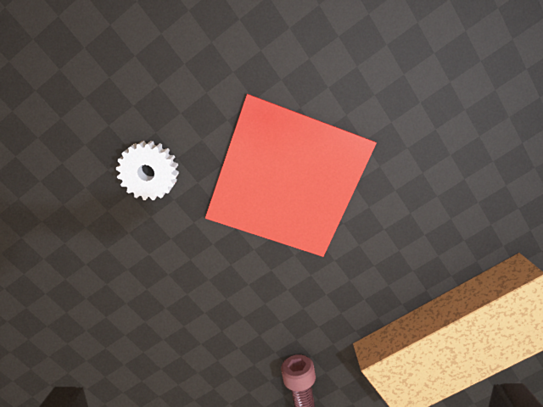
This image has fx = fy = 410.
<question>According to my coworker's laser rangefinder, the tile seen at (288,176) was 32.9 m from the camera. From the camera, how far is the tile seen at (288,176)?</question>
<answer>That 32.9 m doesn't fit this picture. I'd estimate 32.9 cm.</answer>
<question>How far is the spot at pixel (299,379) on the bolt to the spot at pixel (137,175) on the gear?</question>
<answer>23.1 cm</answer>
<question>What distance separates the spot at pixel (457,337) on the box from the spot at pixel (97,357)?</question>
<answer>33.4 cm</answer>
